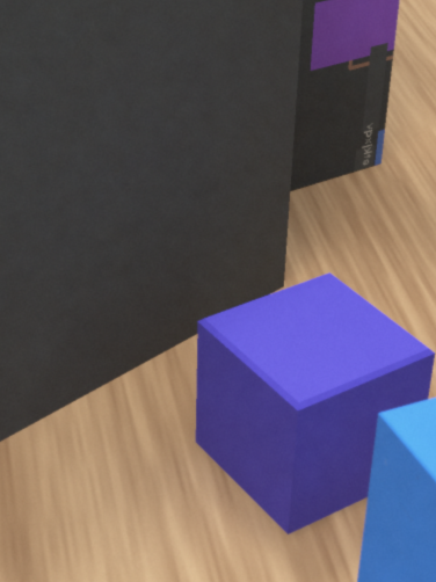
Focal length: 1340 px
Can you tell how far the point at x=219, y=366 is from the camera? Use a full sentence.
Along the camera's viewing axis, the point at x=219, y=366 is 0.365 meters out.
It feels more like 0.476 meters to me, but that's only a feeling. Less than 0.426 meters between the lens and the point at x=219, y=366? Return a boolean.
True
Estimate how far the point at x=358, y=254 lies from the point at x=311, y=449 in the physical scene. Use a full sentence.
Measured in 3D, the distance from the point at x=311, y=449 to the point at x=358, y=254 is 0.148 meters.
